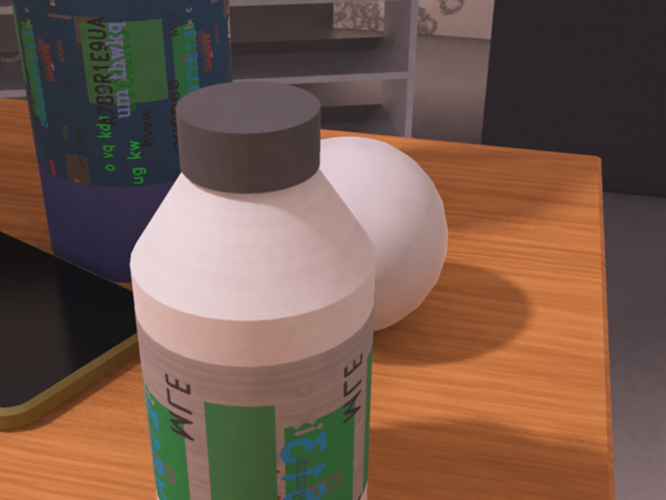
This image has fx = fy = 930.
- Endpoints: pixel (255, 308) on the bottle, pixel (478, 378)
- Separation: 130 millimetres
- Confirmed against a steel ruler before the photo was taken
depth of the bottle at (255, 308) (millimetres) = 183
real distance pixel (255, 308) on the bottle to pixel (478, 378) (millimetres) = 130
